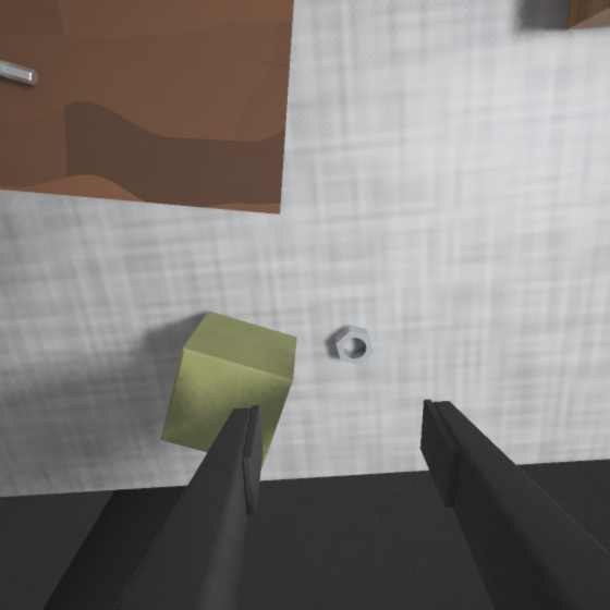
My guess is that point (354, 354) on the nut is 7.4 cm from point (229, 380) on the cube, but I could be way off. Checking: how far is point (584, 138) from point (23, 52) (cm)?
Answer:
23.3 cm.
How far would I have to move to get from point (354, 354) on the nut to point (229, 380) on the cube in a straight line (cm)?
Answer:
6.8 cm.
